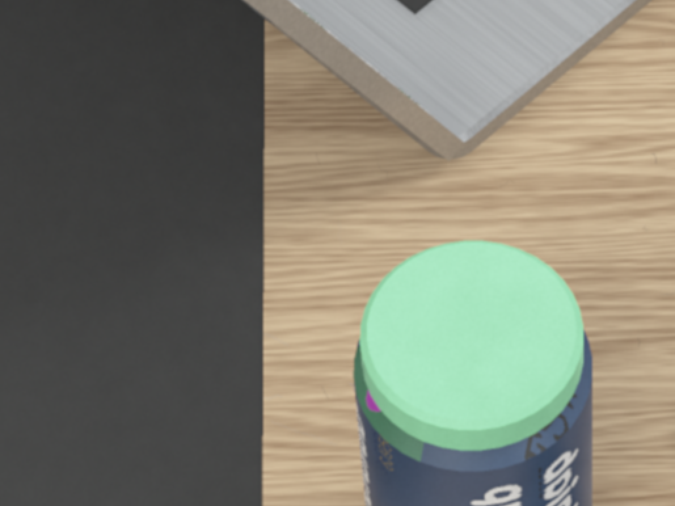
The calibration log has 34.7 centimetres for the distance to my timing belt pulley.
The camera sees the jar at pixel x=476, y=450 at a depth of 108.8 centimetres.
